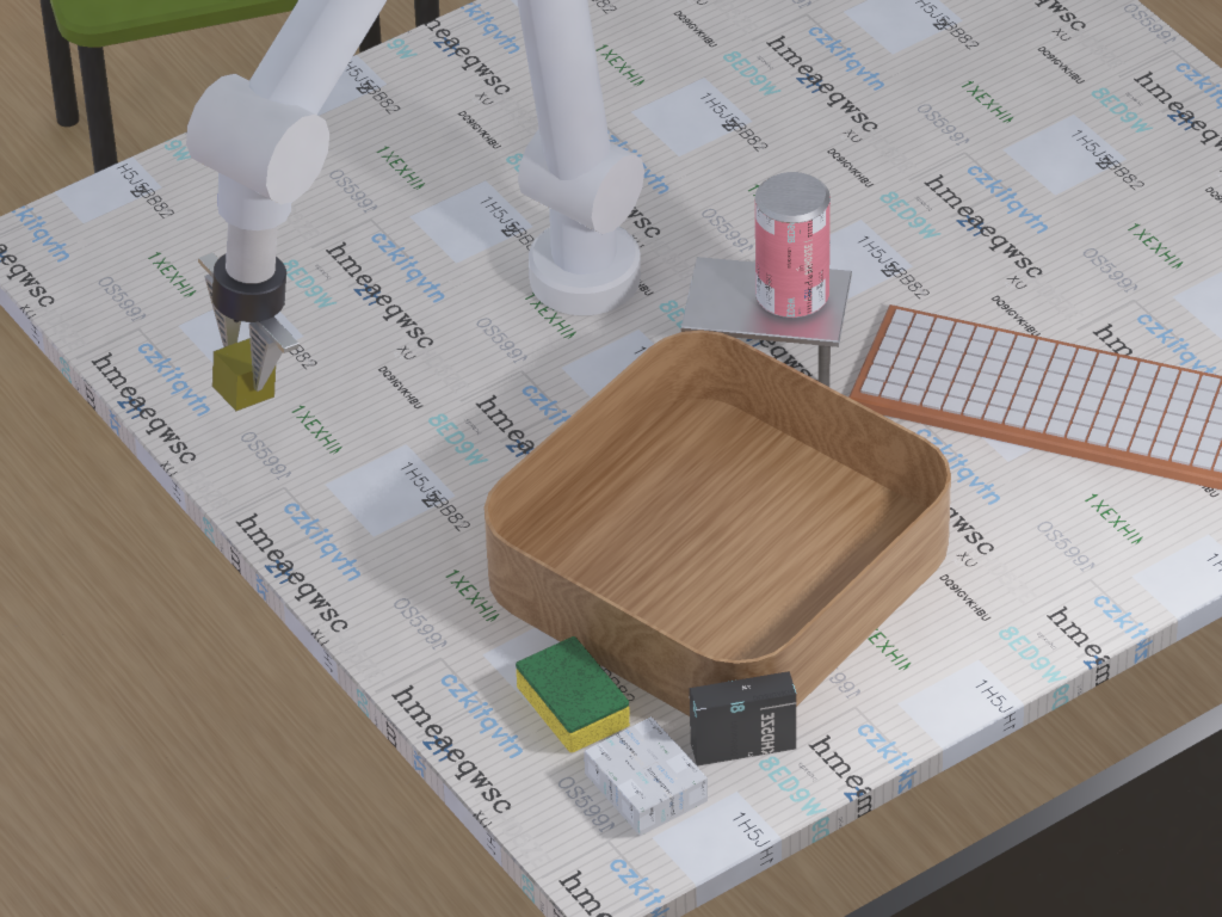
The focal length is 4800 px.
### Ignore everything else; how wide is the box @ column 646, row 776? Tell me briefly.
About 0.09 metres.

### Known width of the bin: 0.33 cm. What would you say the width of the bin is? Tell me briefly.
0.33 cm can't be right. It looks like about 0.33 metres.

